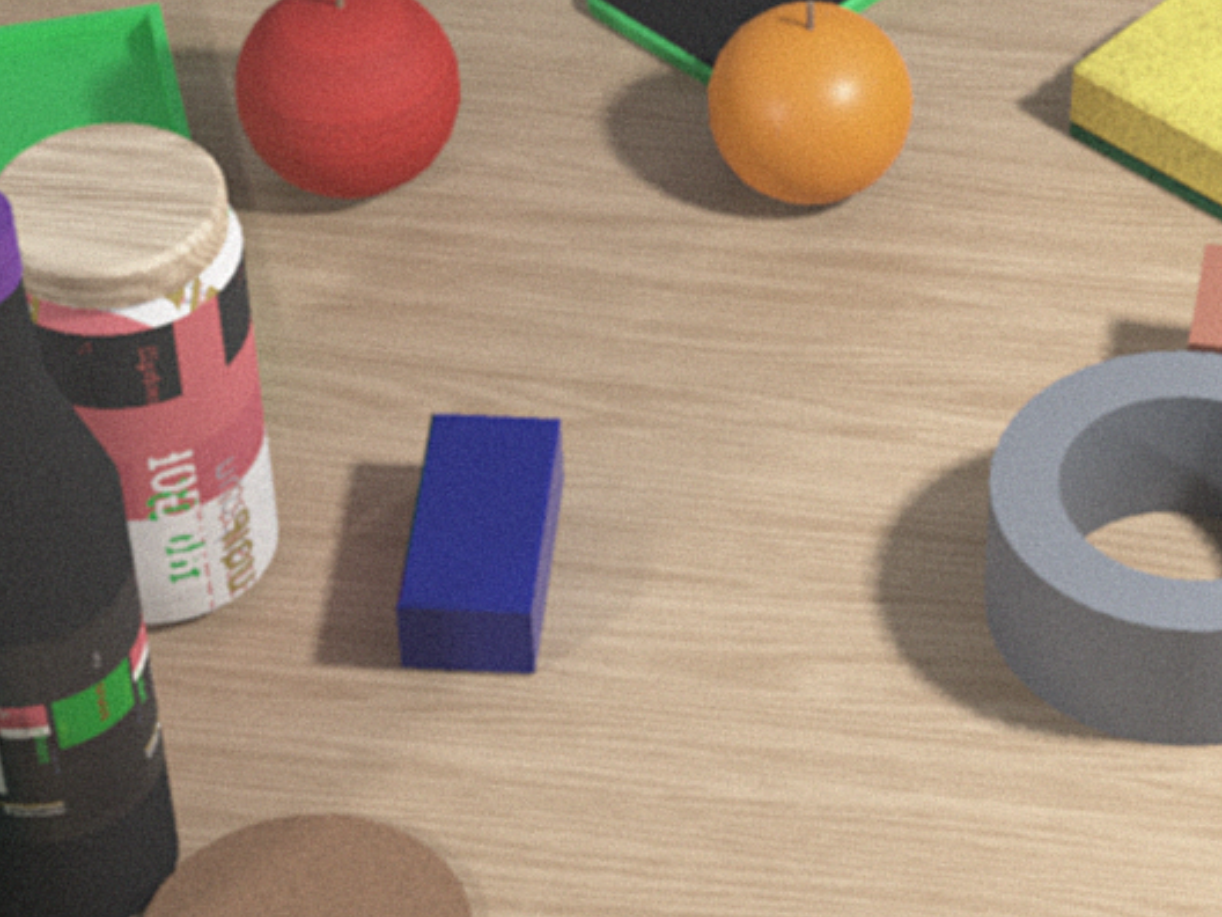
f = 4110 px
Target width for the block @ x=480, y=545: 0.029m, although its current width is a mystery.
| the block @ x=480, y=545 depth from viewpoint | 1.19m. |
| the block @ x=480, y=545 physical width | 0.041m. |
